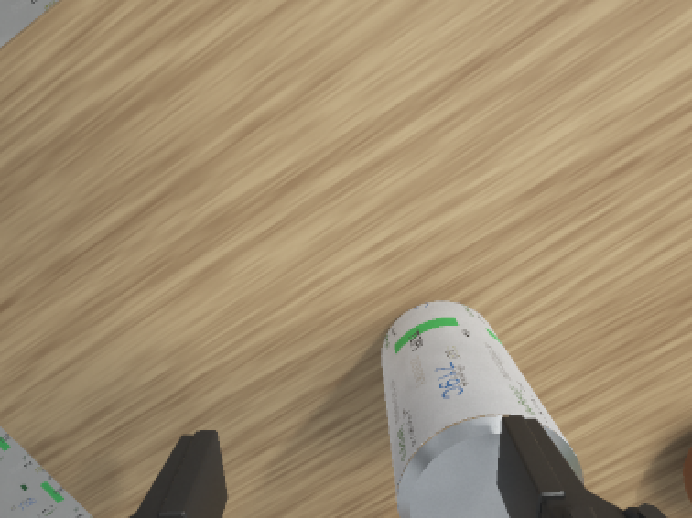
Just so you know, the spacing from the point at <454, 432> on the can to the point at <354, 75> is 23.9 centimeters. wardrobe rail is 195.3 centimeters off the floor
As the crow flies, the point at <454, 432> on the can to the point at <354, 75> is 23.9 centimeters.
